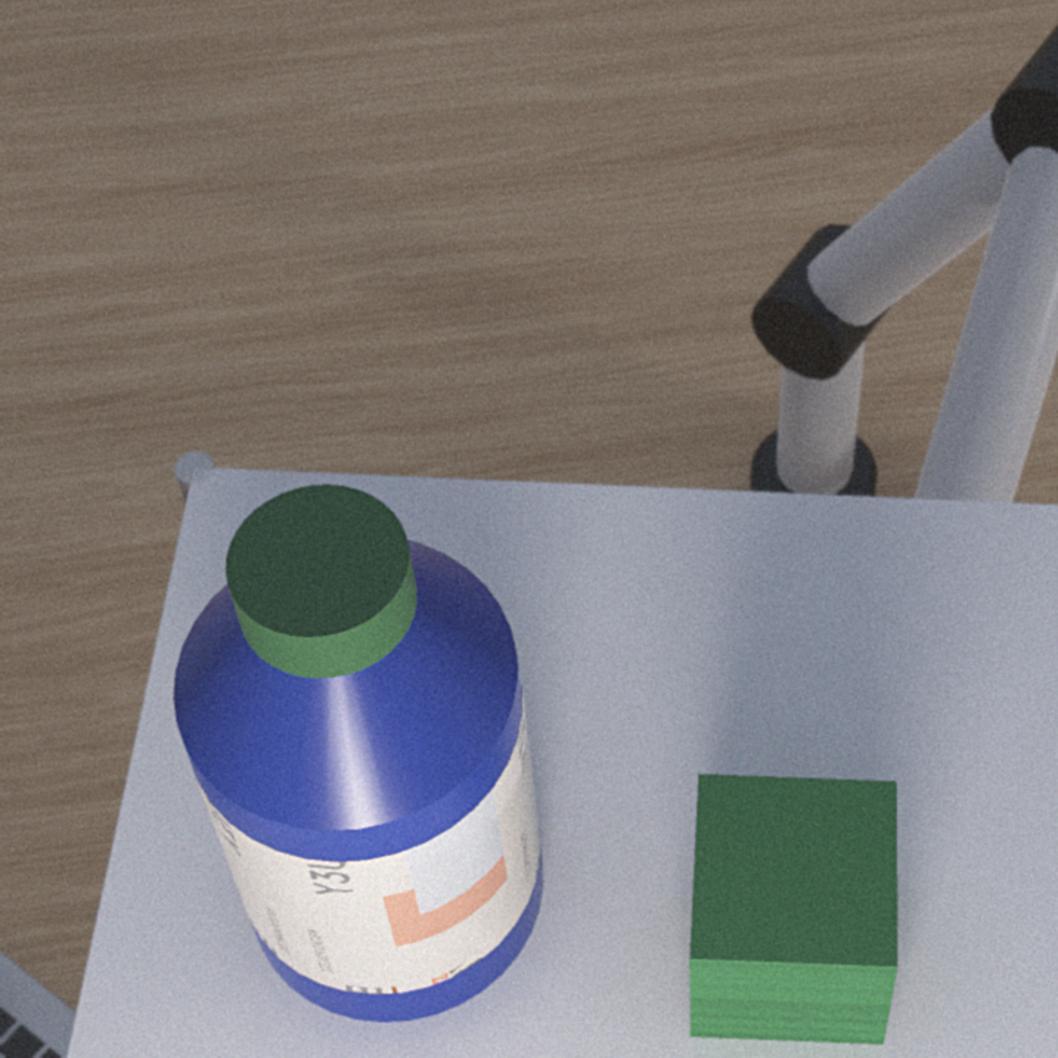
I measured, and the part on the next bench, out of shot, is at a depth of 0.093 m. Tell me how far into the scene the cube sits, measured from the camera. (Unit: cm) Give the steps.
Physical size ≈ 3.8 cm
Edges: (693, 905), (896, 913)
Apparent size = √((896 − 693)² + (913 − 905)²) = 203 px
Focal length ≈ 2290 px
Depth = focal length × physical size / apparent size = 2290 × 3.8 / 203 = 42.9 cm
